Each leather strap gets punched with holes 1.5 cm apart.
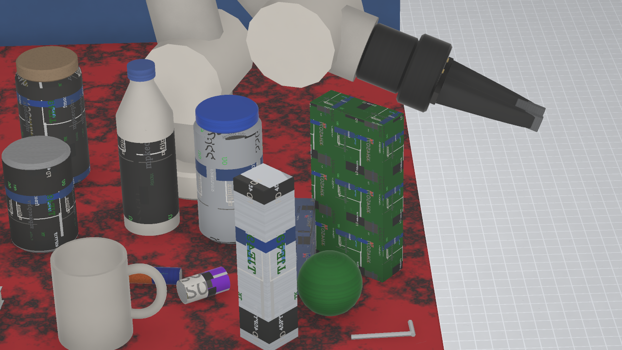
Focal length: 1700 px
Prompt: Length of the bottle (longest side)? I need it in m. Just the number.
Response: 0.2

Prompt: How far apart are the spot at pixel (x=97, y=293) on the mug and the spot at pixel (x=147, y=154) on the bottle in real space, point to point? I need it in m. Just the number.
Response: 0.23

